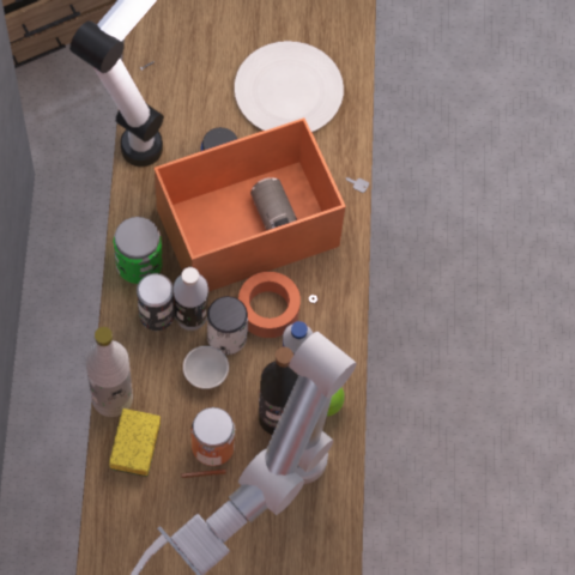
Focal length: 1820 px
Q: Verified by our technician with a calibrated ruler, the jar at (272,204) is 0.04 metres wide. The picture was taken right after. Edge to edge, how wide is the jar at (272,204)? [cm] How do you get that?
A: Real size = 4.0 cm, as given
So the width is 4.0 cm.
